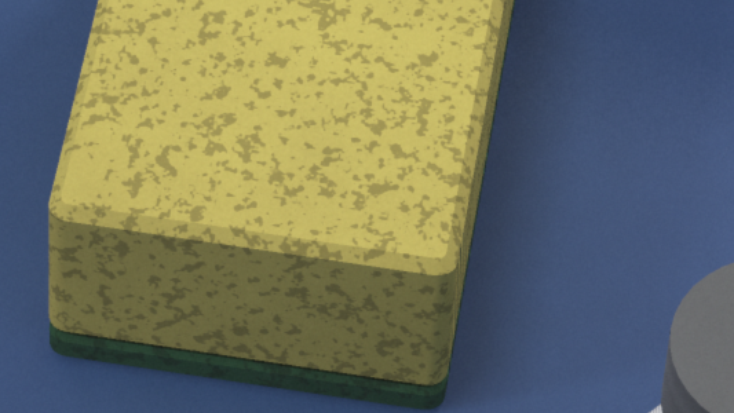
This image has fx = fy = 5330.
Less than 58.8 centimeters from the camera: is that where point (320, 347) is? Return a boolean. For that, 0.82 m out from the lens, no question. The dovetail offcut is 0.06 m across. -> false
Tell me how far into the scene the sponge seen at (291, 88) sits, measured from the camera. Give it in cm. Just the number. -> 82.1
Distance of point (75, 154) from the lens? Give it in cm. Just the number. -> 81.1
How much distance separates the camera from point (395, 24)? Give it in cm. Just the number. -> 83
